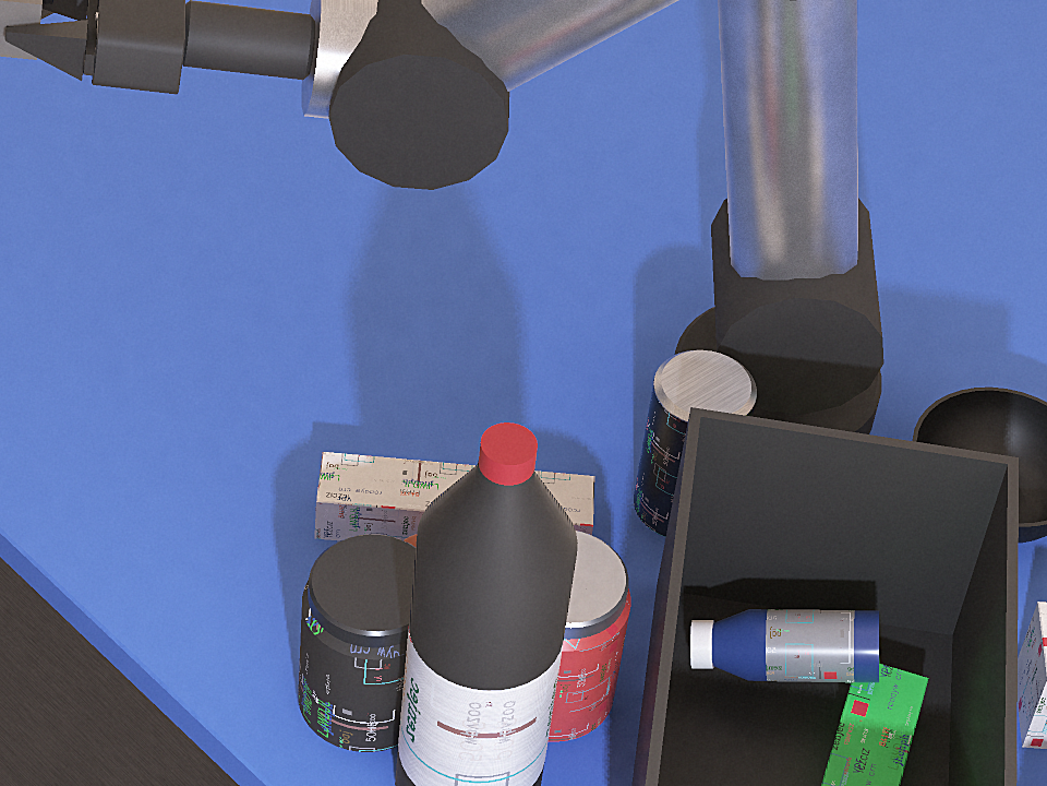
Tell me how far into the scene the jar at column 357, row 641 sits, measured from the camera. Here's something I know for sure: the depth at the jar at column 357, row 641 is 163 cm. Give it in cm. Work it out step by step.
Distance from the camera: about 163.0 cm (your figure)
No estimate is needed, so the answer is 163.0 cm.
